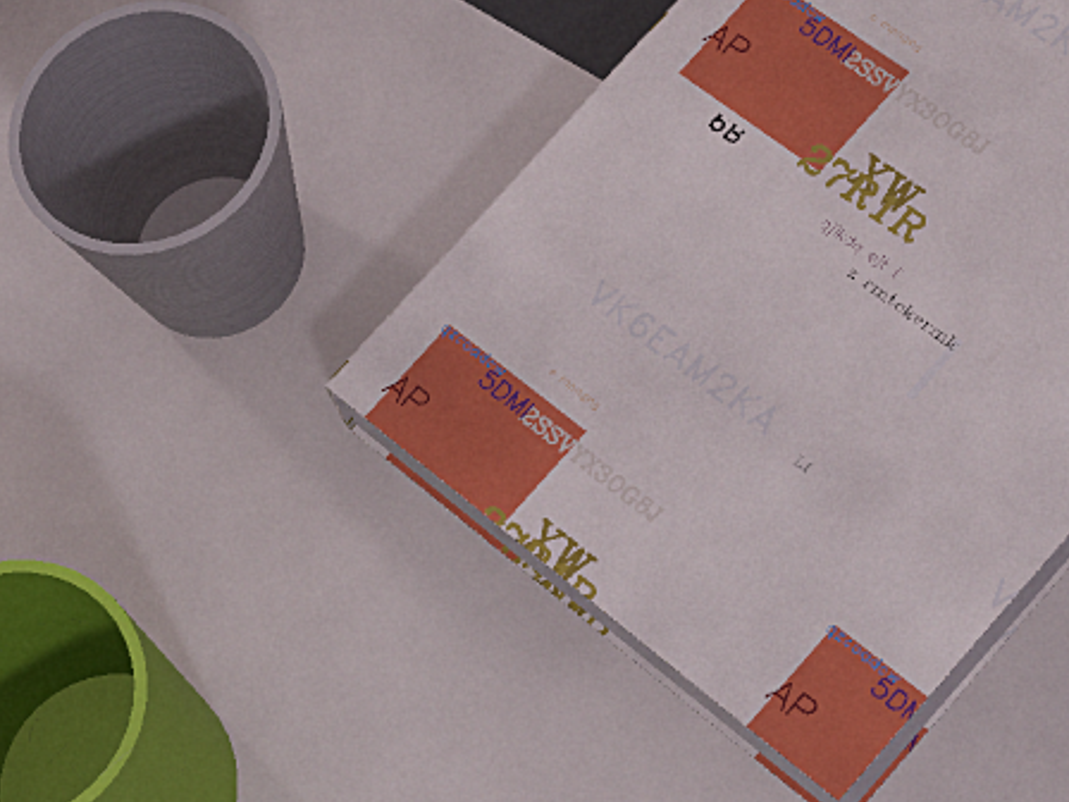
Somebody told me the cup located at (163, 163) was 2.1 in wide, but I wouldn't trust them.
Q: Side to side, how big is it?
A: ~2.7 in
